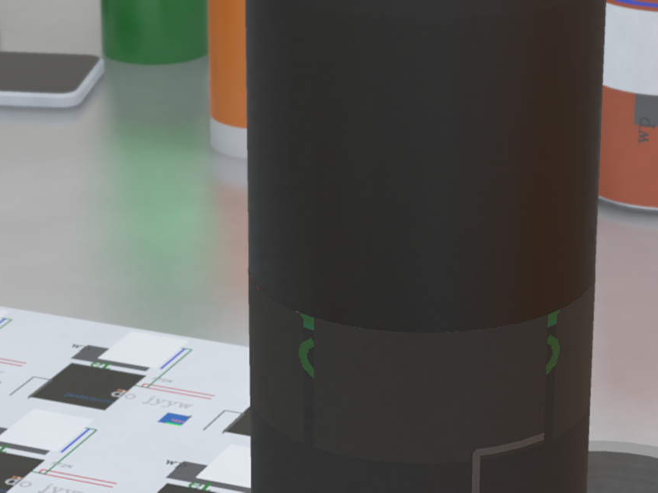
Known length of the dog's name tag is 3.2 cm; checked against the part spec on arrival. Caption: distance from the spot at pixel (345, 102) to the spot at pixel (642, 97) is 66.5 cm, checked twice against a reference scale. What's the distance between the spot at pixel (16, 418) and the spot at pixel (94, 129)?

Approximately 42.3 cm

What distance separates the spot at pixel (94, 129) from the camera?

Approximately 152.5 cm

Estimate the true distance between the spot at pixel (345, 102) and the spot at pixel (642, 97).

66.5 cm

